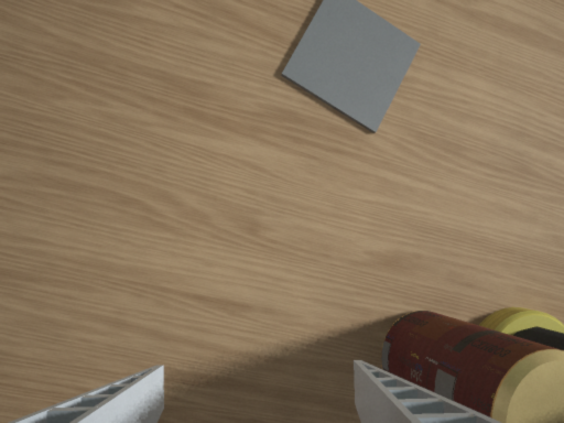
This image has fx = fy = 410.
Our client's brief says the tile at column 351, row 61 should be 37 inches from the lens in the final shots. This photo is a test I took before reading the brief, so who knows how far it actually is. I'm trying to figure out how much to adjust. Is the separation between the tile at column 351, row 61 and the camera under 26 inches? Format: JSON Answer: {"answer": true}
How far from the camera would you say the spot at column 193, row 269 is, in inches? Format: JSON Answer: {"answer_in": 11}
